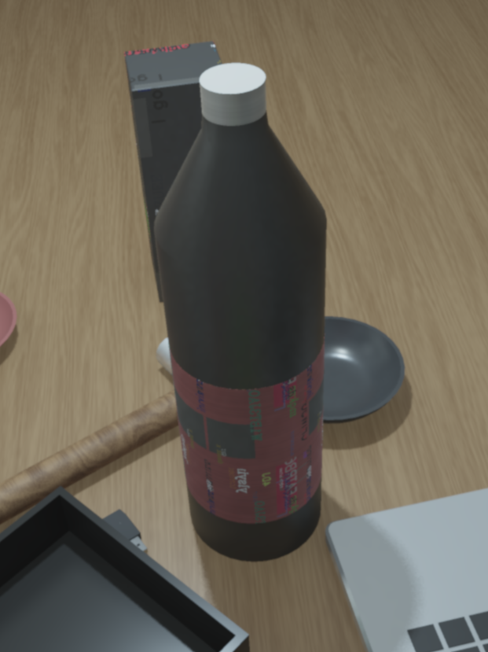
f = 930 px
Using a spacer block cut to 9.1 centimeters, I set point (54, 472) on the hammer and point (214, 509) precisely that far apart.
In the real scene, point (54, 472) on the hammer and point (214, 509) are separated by 9.1 centimeters, point to point.
